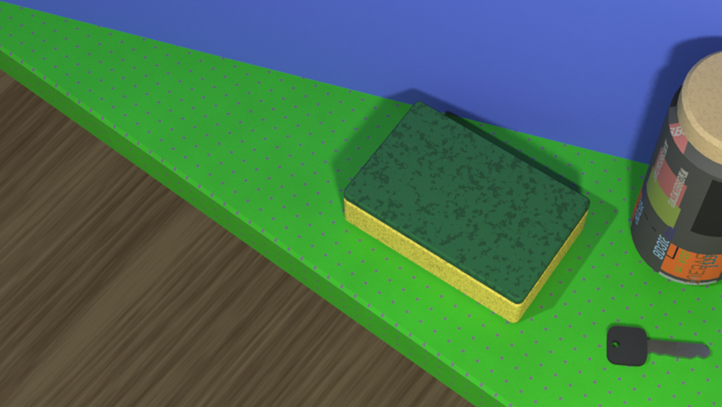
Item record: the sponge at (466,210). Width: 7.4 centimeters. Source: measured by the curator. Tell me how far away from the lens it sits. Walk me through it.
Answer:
Real size ~ 7.4 cm (your figure)
Edges: (426, 269), (501, 147)
Size in the image = sqrt((501 - 426)**2 + (269 - 147)**2) = 143 px
Focal length ~ 1360 px
Depth = focal length * real size / size in the image = 1360 * 7.4 / 143 = 70.4 cm
